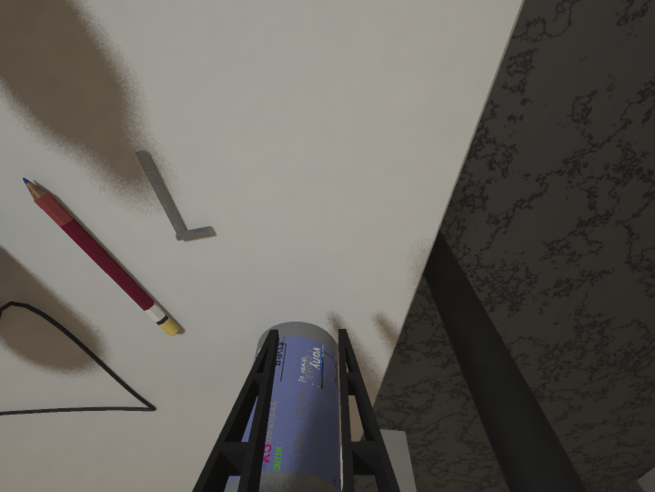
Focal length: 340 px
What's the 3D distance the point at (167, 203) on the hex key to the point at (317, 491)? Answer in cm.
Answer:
17.3 cm
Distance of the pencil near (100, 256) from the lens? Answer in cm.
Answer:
21.4 cm
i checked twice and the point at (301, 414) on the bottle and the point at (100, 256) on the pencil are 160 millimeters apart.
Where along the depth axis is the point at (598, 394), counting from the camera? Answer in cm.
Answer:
184.2 cm
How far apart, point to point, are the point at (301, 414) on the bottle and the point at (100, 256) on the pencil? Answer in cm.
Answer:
16 cm
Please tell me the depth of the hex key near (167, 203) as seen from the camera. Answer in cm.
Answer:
19.8 cm
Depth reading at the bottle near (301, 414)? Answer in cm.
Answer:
19.4 cm
